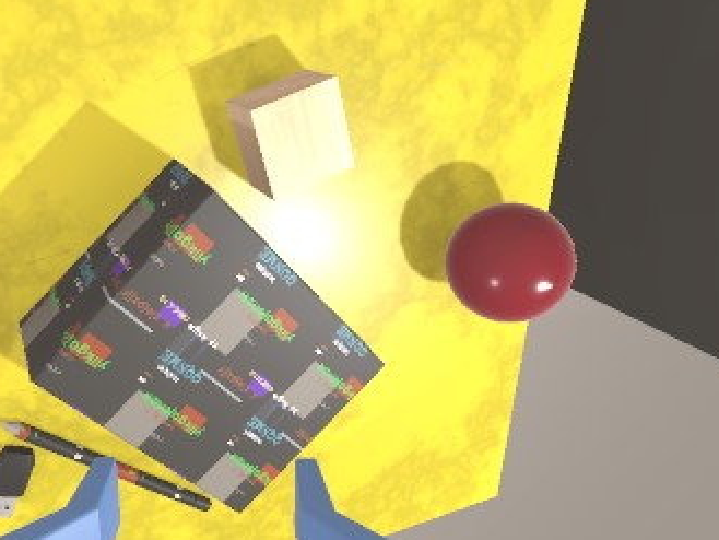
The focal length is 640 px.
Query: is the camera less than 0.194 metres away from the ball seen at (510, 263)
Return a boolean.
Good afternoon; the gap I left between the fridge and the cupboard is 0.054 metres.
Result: False.
